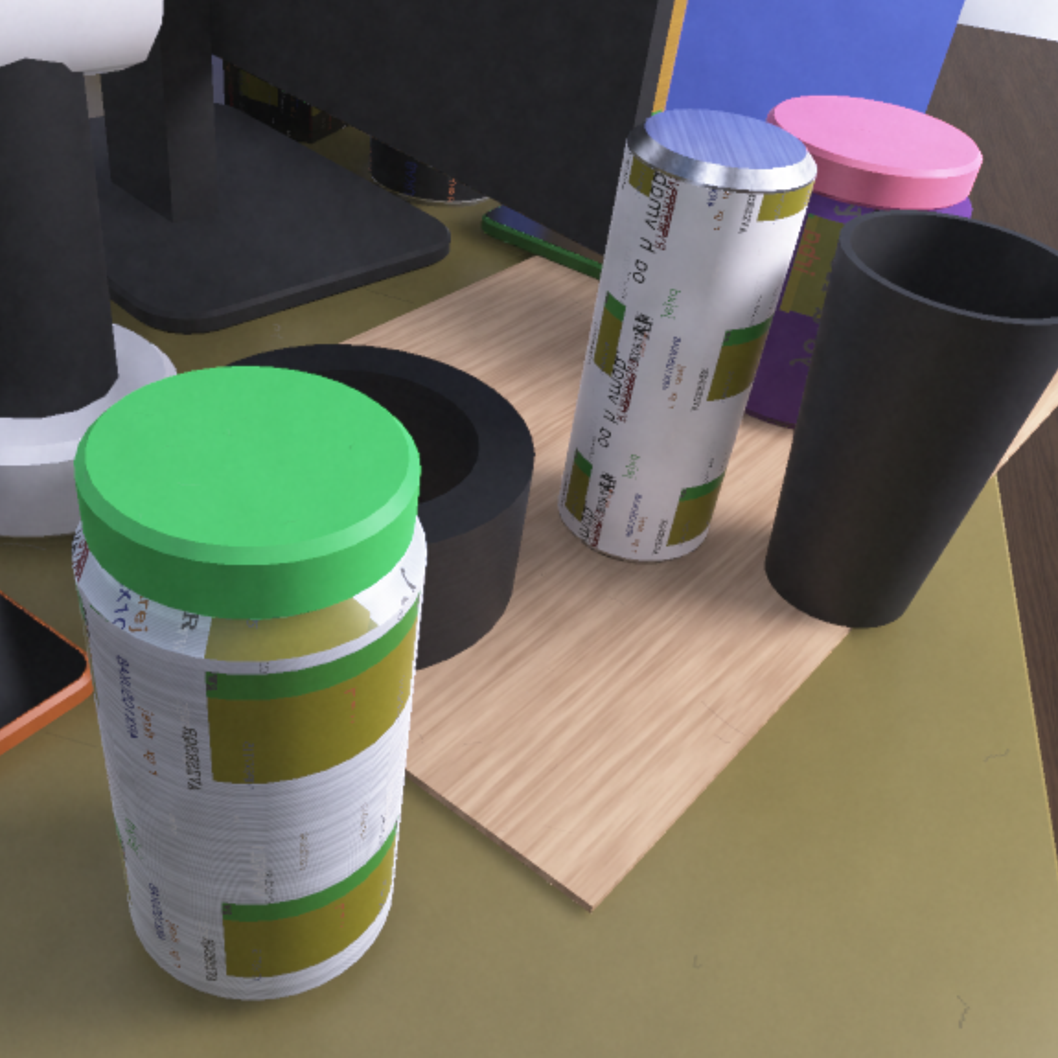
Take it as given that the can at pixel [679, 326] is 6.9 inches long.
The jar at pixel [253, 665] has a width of 2.9 inches.
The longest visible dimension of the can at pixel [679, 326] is 6.9 inches.
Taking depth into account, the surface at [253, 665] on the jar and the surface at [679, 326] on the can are 9.6 inches apart.
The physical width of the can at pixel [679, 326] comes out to 2.5 inches.
